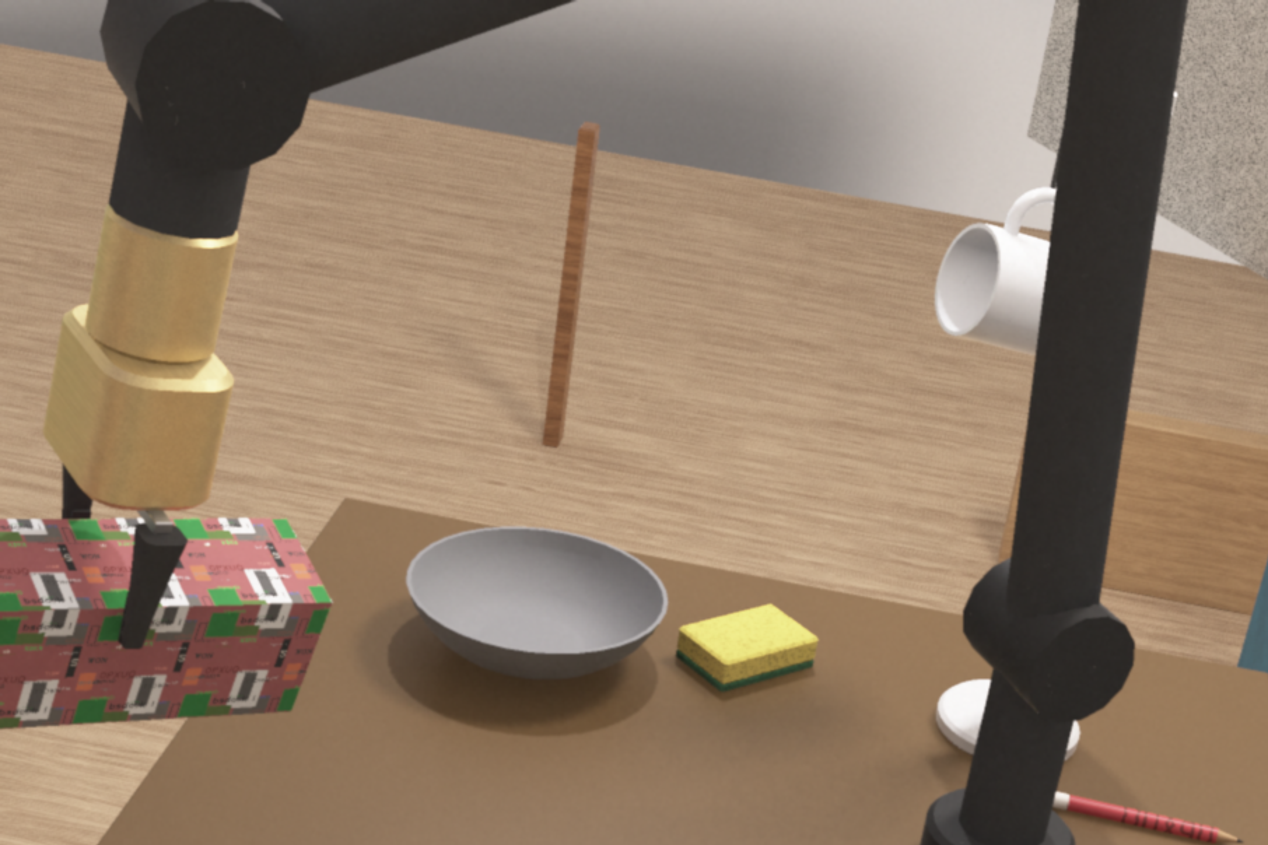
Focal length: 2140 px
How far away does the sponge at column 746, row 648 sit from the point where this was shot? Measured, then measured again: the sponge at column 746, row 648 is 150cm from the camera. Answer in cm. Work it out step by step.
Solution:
Distance ~ 150.0 cm (from the question)
Answer: 150.0 cm
